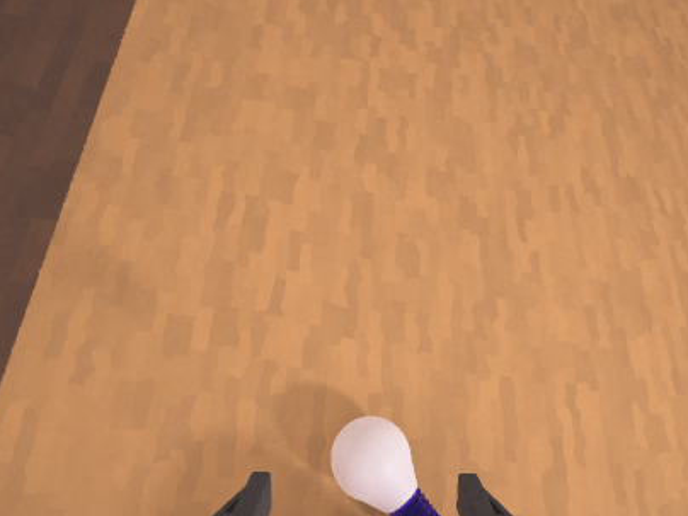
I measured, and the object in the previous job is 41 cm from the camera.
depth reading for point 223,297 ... 30.6 cm
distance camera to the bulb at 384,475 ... 22.1 cm
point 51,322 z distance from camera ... 28.2 cm
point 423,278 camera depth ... 33.7 cm
